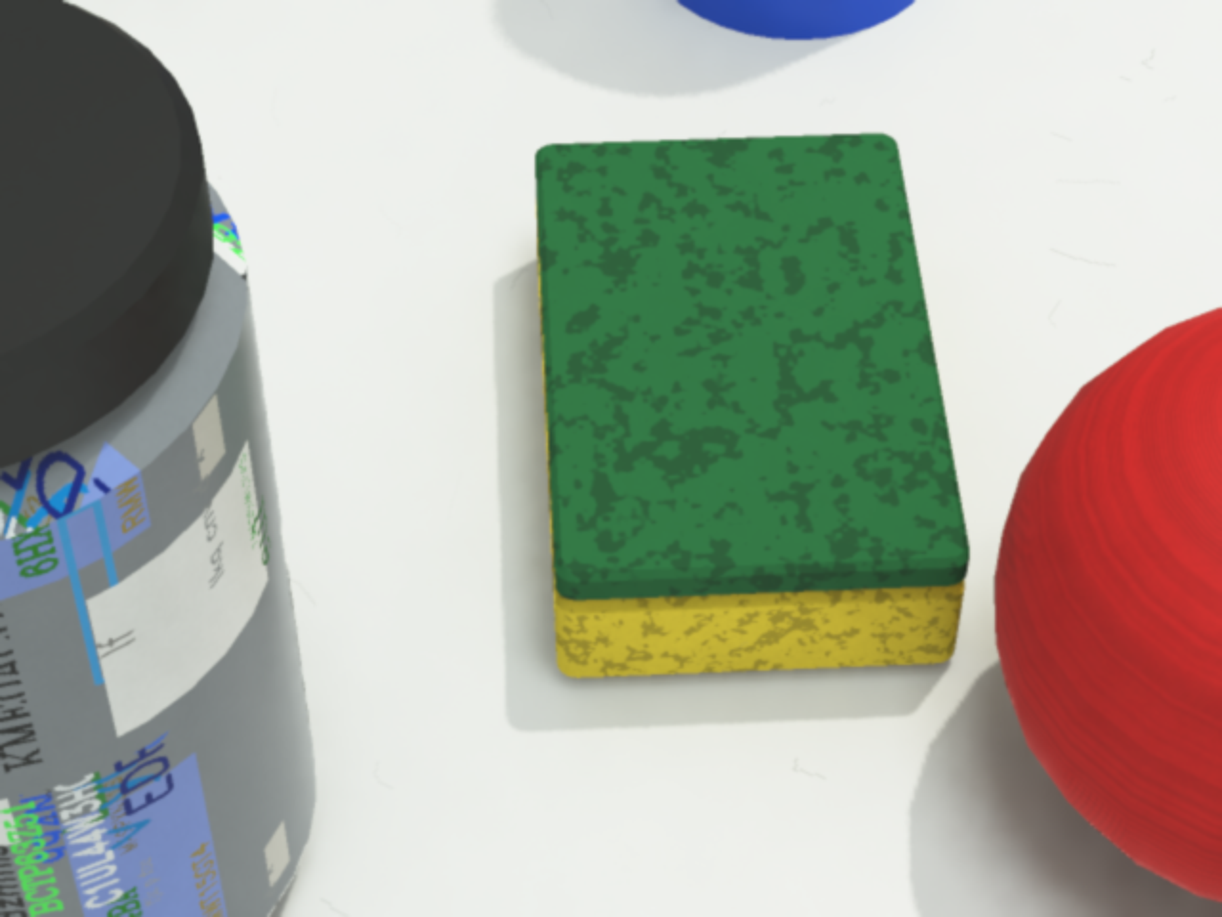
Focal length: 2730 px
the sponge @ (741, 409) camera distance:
39 cm.
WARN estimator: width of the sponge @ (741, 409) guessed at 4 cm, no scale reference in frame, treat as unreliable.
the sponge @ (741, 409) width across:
6 cm.
